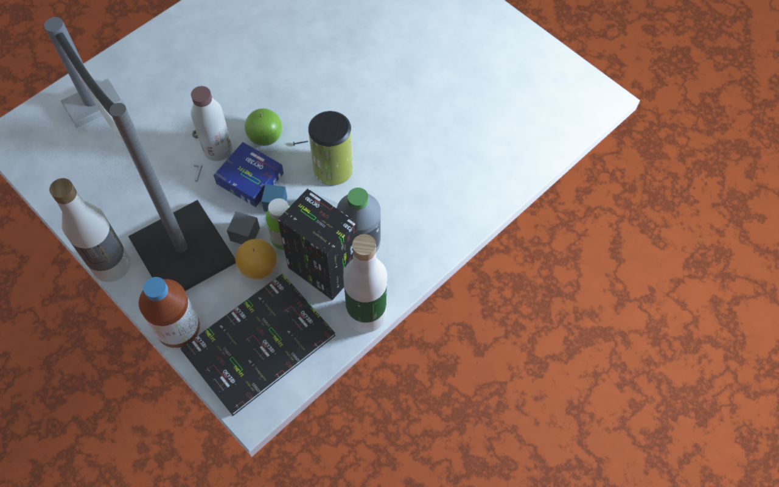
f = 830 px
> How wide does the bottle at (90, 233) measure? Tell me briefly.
The width of the bottle at (90, 233) is 59 mm.
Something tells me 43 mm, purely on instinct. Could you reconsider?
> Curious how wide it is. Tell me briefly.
Edge to edge, the bottle at (90, 233) spans 59 mm.
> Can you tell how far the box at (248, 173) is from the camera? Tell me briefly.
The depth at the box at (248, 173) is 1341 mm.
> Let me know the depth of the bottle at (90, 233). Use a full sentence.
The bottle at (90, 233) has a depth from the camera of 1157 mm.
